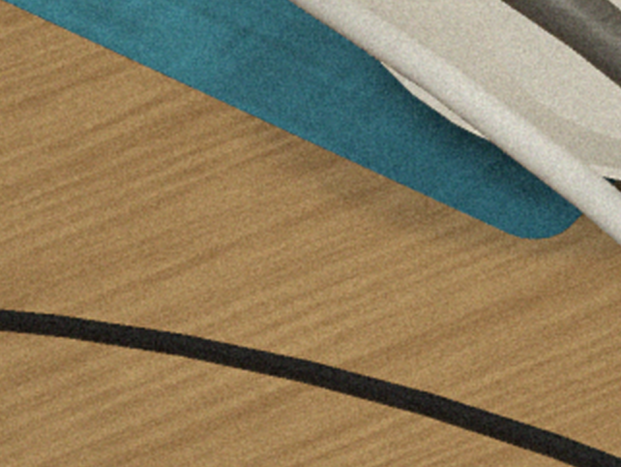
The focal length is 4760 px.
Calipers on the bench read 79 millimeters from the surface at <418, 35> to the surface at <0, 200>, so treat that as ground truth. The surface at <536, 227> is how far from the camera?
816 millimeters

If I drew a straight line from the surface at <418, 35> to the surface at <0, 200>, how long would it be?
79 millimeters

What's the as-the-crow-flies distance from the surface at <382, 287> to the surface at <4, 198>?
69 millimeters

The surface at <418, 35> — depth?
835 millimeters

